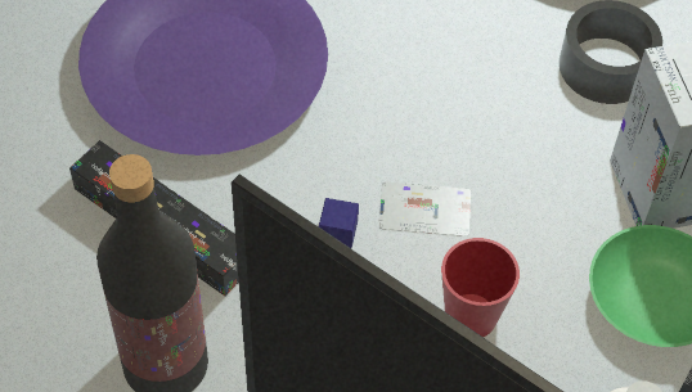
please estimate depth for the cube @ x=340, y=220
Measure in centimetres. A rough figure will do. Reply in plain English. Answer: 129cm, roughly.
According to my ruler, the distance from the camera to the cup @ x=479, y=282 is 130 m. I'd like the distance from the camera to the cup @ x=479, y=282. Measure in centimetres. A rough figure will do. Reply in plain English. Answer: That 130 m doesn't fit this picture. I'd estimate 127cm.
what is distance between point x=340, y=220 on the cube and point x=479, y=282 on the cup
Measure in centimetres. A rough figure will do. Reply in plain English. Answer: Approximately 14cm.
